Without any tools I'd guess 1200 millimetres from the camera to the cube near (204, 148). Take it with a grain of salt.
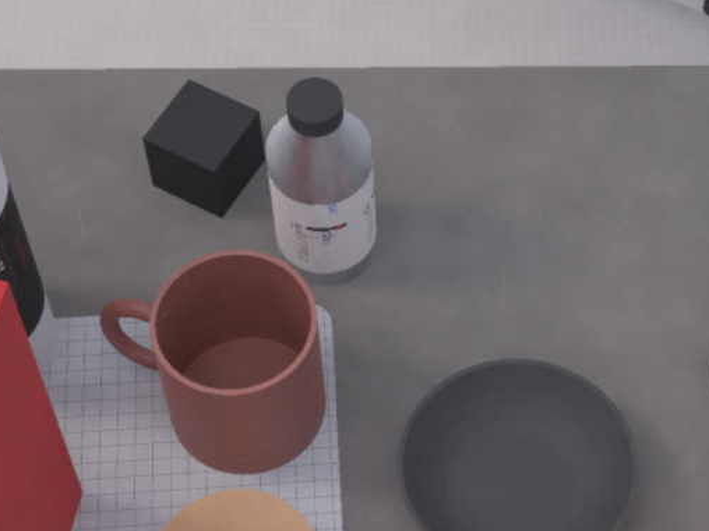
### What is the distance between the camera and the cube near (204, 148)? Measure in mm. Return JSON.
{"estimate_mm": 1136}

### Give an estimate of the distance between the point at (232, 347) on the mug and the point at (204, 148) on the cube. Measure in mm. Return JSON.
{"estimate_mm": 117}

